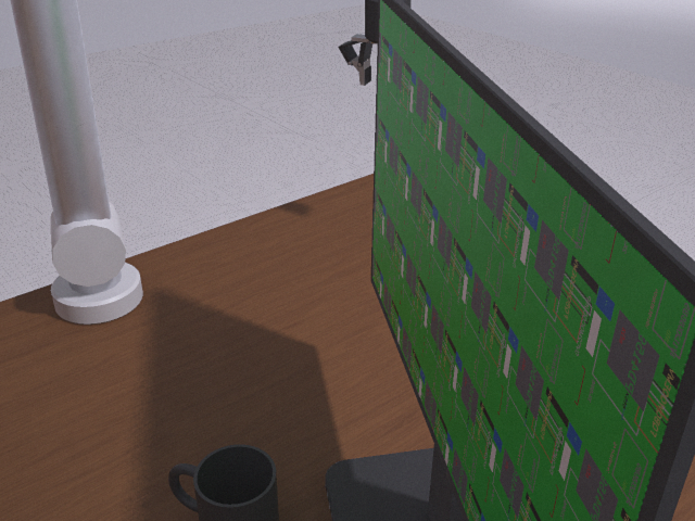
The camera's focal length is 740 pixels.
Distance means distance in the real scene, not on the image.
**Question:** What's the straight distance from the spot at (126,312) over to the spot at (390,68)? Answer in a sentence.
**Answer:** Going straight from the spot at (126,312) to the spot at (390,68) covers 532 millimeters.

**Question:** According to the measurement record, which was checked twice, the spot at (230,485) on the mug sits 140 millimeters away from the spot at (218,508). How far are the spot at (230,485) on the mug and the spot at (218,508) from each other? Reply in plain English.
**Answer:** Straight-line distance, the spot at (230,485) on the mug to the spot at (218,508): 140 millimeters.

